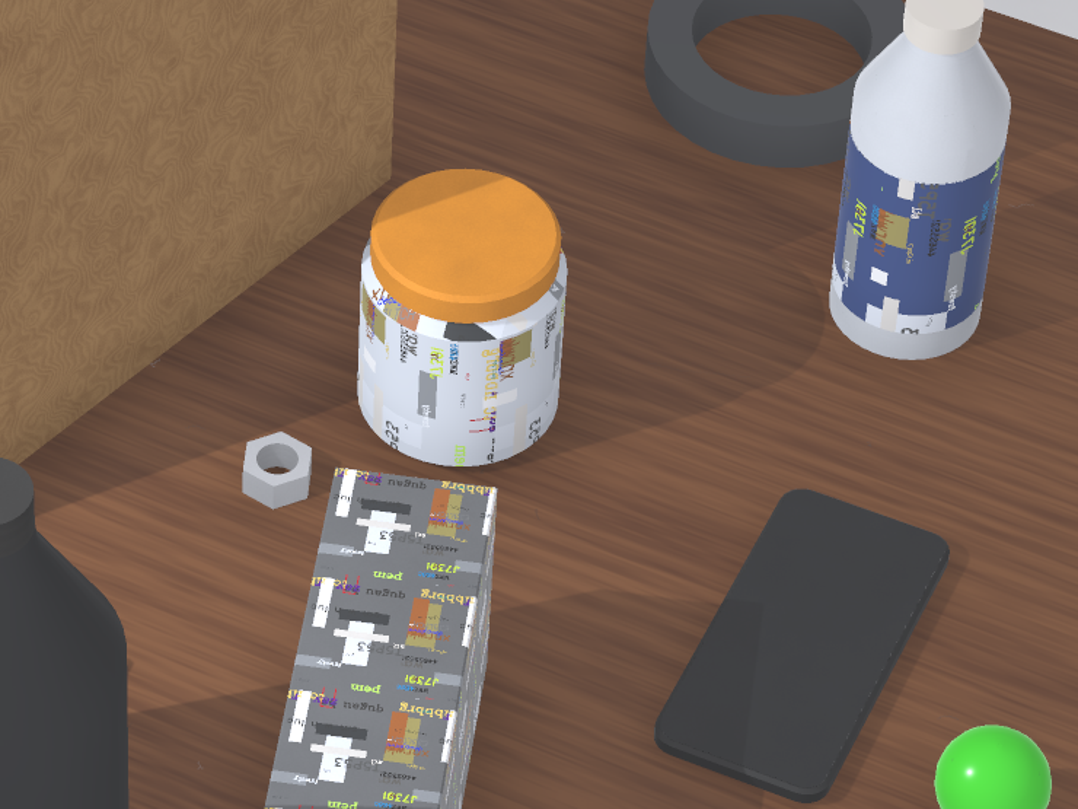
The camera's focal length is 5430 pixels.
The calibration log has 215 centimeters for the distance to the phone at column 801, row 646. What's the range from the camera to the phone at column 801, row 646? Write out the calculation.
Distance: about 215.0 cm (from the question)
So the depth is 215.0 cm.
